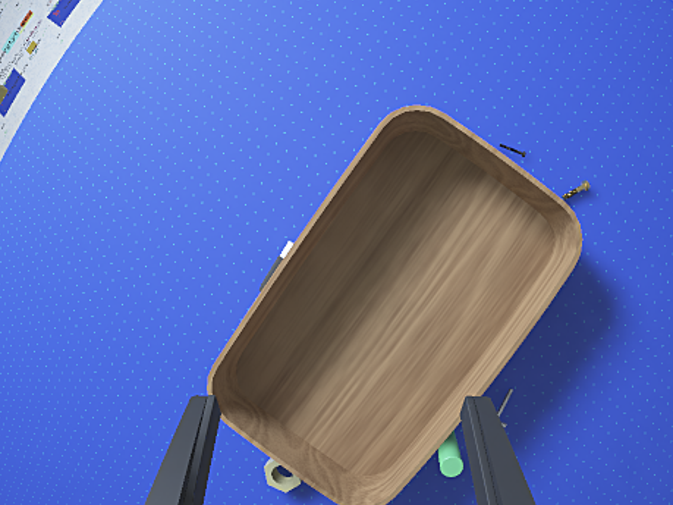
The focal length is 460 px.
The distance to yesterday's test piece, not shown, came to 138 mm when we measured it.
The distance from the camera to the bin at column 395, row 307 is 378 mm.
